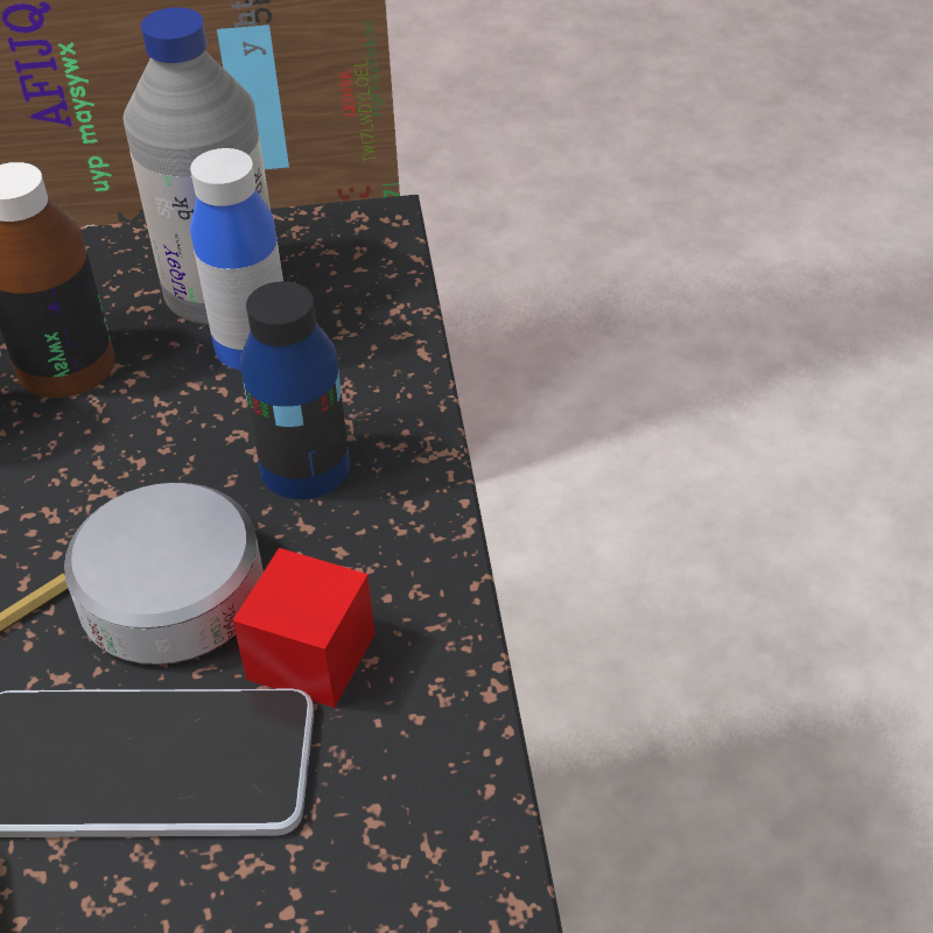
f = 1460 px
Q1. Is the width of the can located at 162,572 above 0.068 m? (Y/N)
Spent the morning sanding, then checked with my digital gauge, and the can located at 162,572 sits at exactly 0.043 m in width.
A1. N

